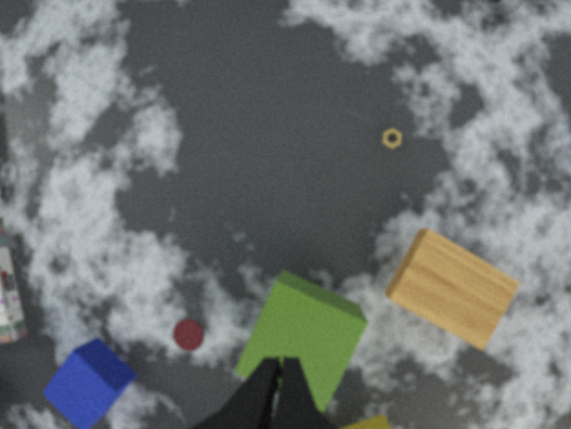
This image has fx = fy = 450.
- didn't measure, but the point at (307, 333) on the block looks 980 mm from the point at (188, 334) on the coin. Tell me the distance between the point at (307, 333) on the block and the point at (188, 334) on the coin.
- ~85 mm
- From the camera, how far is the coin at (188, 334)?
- Close to 253 mm.
